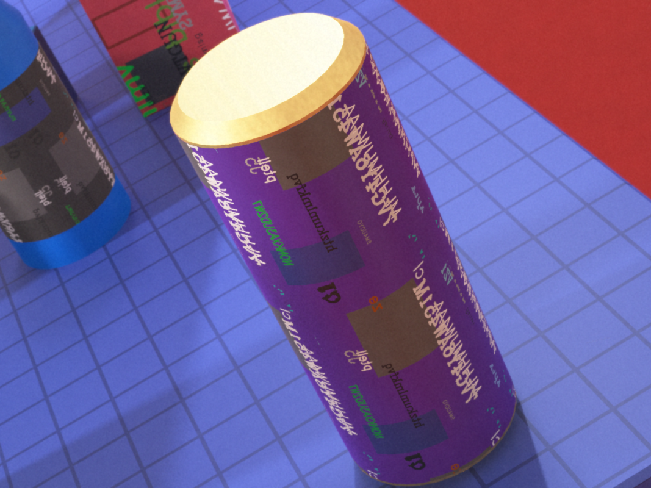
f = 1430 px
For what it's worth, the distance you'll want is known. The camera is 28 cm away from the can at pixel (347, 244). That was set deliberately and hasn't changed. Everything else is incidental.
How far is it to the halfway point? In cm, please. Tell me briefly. That would be 14 cm.
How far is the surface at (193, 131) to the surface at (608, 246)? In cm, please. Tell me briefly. Straight line: 13 cm.
